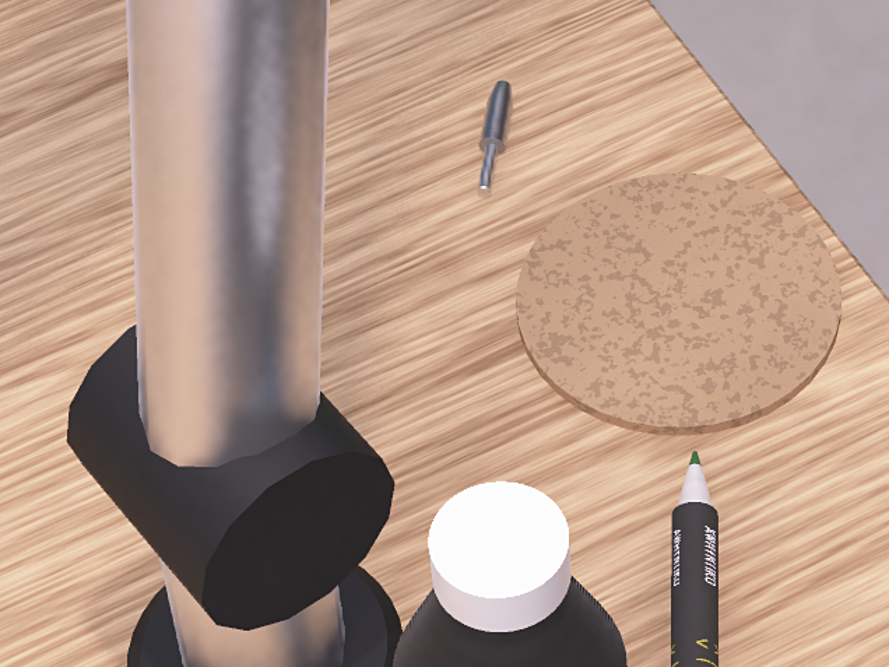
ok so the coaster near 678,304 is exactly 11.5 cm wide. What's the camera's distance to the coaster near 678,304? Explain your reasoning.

True size = 11.5 cm, as given
Opposite edges: (516, 304), (840, 304)
Apparent size = 840 - 516 = 324 px
Focal length ≈ 3370 px
Depth = focal length · true size / apparent size = 3370 · 11.5 / 324 = 119.6 cm
